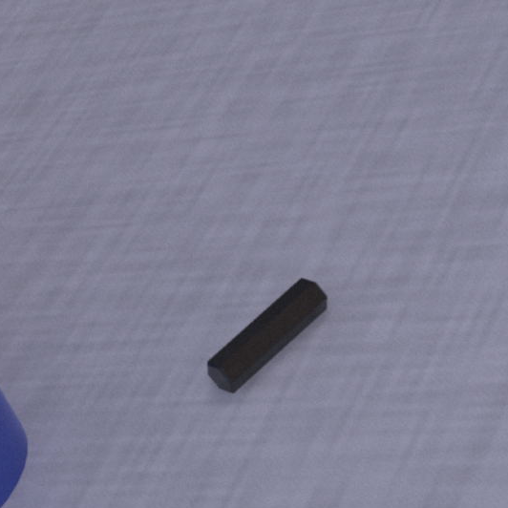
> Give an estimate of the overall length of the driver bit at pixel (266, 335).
~3.3 cm.
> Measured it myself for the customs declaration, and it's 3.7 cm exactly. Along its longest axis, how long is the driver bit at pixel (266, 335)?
3.7 cm.
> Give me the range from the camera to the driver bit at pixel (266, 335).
~53.6 cm.
